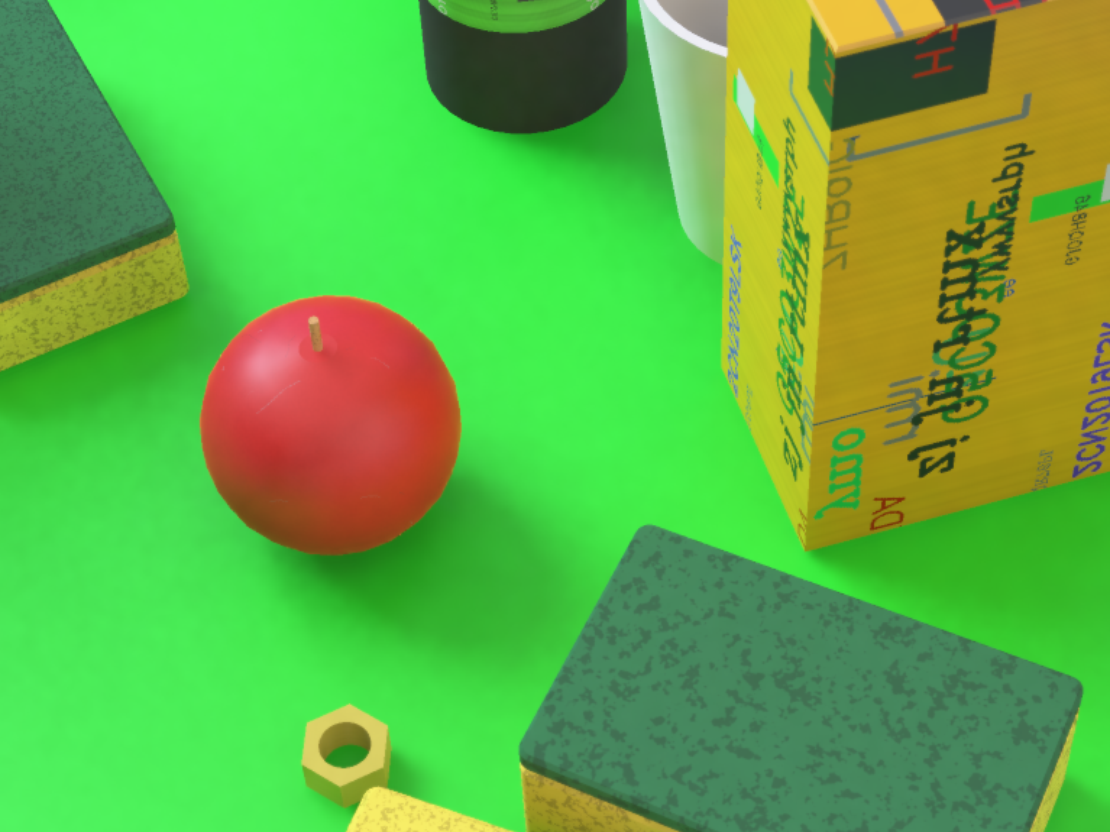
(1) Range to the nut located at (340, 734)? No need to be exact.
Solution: 60 centimeters
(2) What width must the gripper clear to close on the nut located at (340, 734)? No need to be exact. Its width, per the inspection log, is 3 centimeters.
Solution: 3 centimeters
